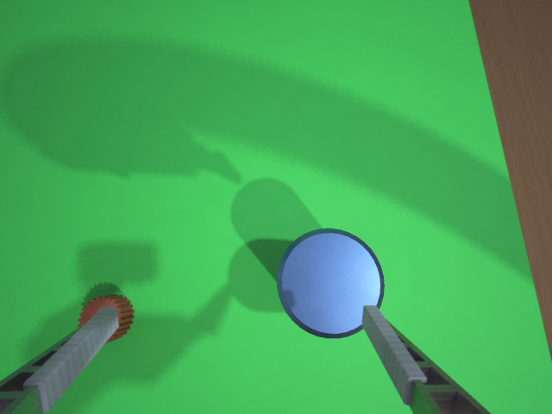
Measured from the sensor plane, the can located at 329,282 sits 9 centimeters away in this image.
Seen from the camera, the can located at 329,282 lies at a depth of 9 centimeters.
